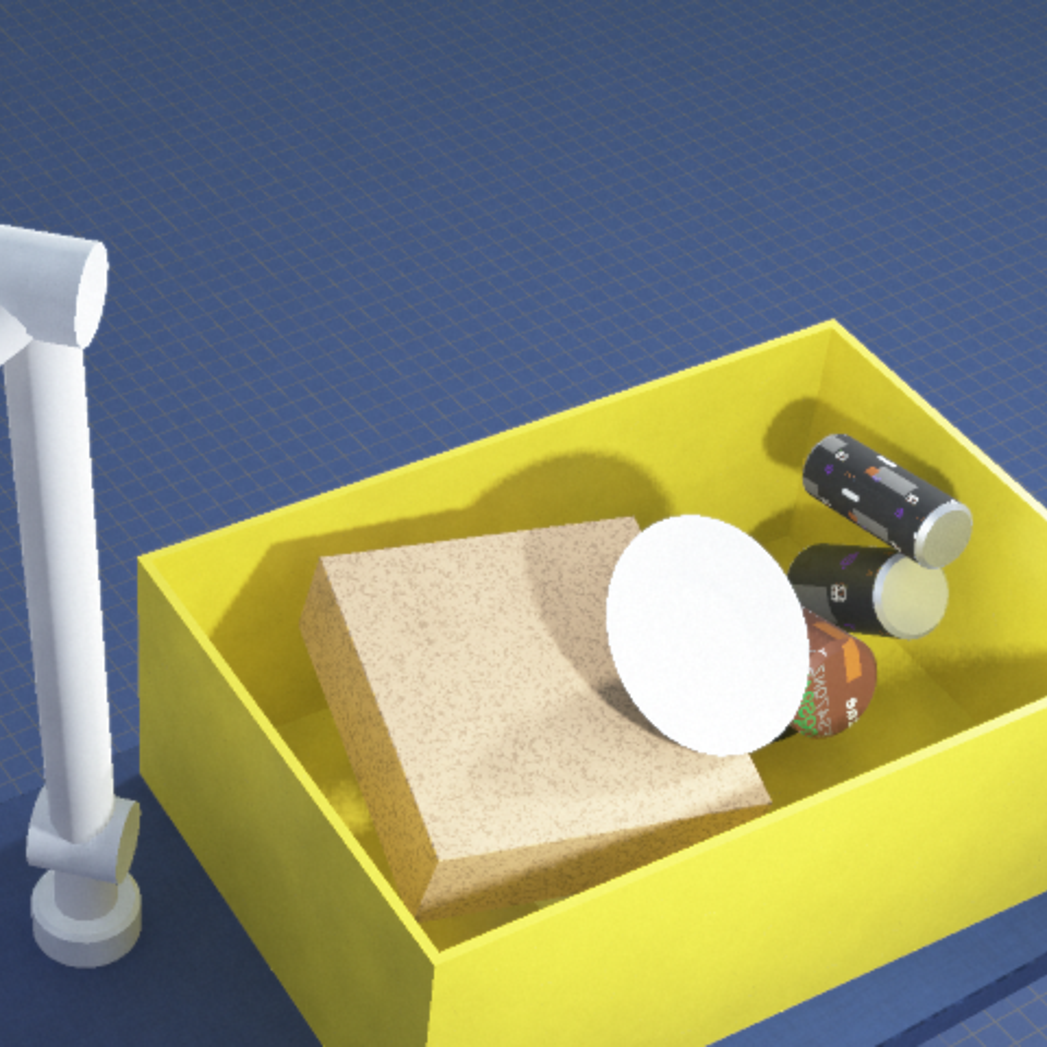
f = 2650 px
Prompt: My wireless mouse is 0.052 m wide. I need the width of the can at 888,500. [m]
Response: 0.05 m

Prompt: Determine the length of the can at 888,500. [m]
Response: 0.13 m

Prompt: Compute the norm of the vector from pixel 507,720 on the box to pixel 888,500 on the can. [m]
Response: 0.35 m

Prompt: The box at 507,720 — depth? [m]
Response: 1.78 m

